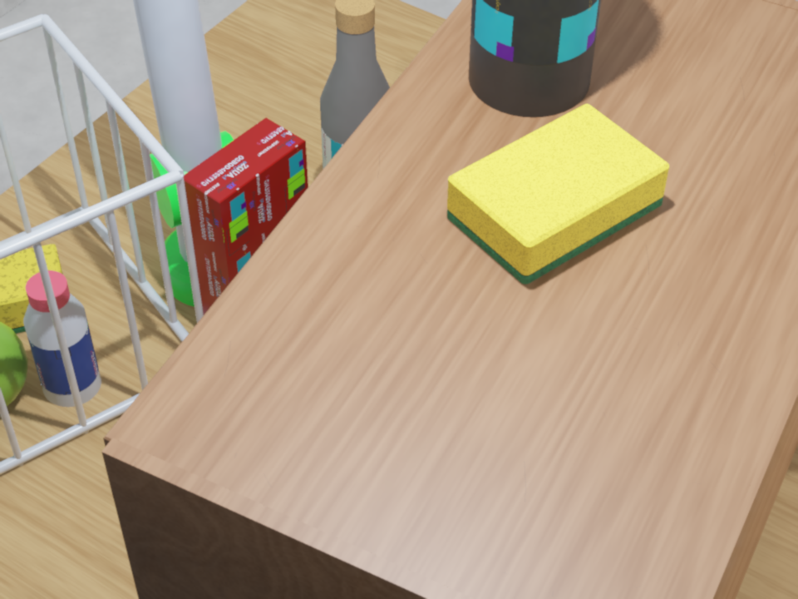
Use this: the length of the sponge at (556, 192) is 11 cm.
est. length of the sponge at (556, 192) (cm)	11
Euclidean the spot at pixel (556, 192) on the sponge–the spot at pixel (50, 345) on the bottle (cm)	45.3
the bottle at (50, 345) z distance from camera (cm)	105.2
